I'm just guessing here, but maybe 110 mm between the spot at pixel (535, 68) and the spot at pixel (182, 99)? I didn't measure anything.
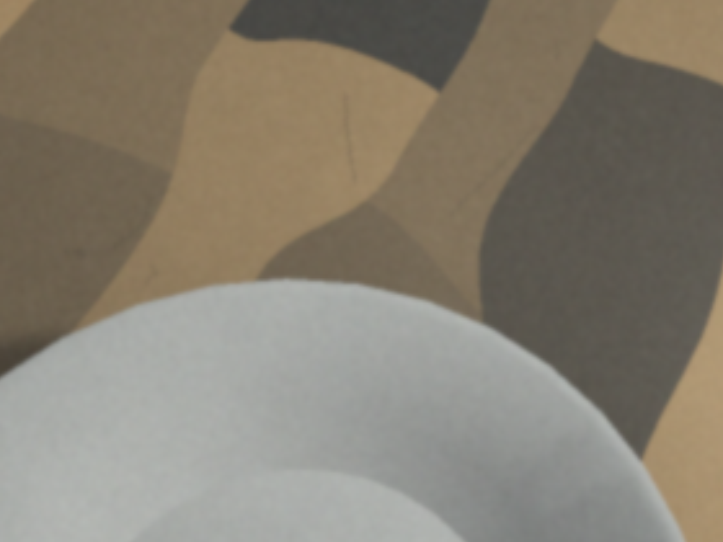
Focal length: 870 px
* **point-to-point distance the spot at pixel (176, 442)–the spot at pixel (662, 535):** 99 mm
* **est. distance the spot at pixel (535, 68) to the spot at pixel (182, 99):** 87 mm
